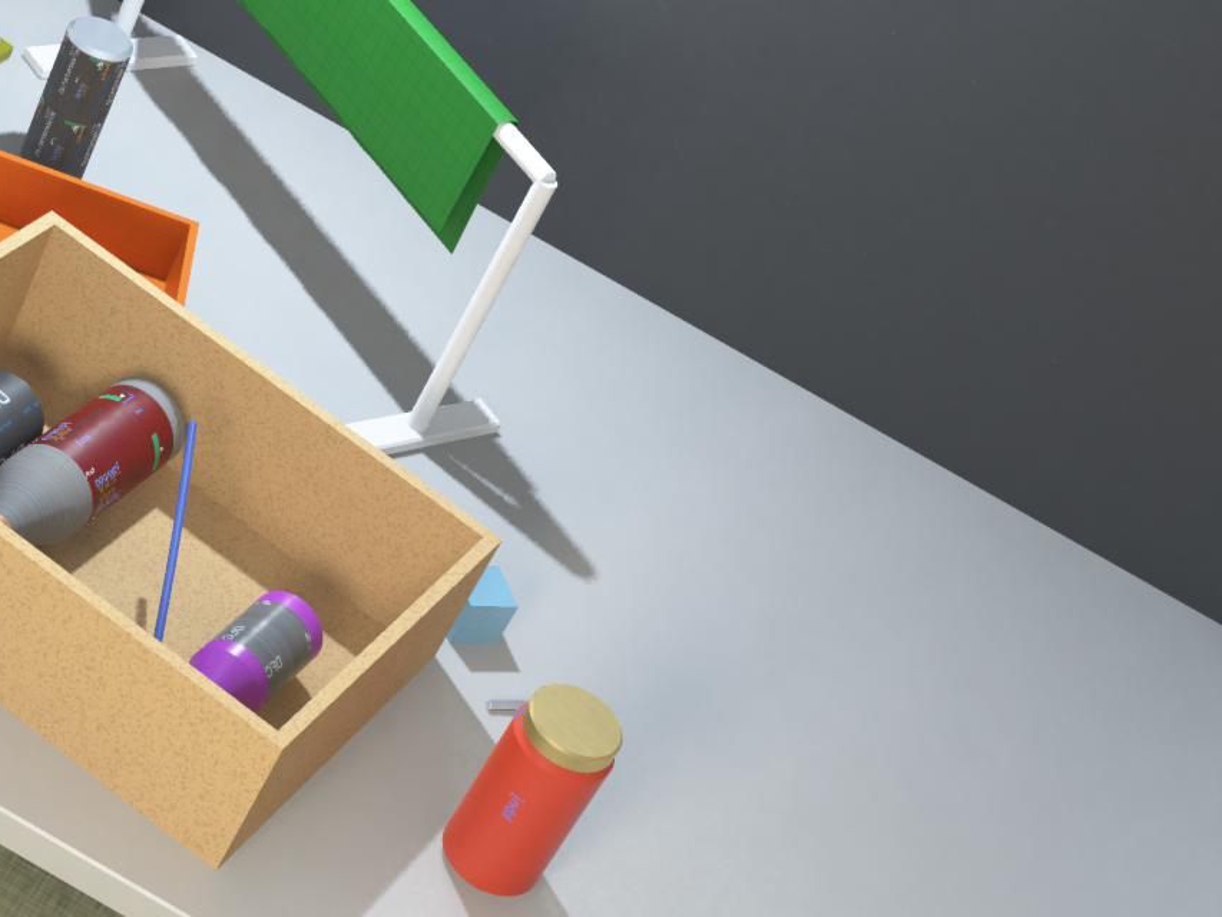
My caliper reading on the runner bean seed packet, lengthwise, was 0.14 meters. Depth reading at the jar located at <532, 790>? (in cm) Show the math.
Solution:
Actual span ≈ 15.2 cm
Edges: (469, 883), (594, 696)
Span in the image = √((594 − 469)² + (883 − 696)²) = 225 px
Focal length ≈ 2950 px
Distance = focal length × actual span / span in the image = 2950 × 15.2 / 225 = 199.3 cm
